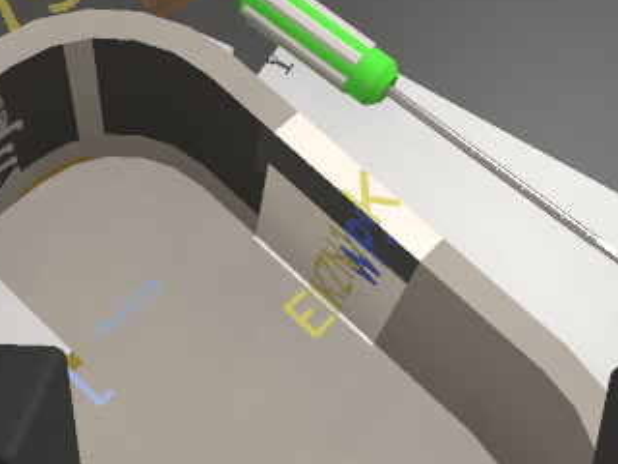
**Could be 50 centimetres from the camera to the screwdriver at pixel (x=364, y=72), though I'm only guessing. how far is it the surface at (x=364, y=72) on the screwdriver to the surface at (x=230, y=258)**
6.5 centimetres

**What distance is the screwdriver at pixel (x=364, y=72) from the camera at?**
27.4 centimetres

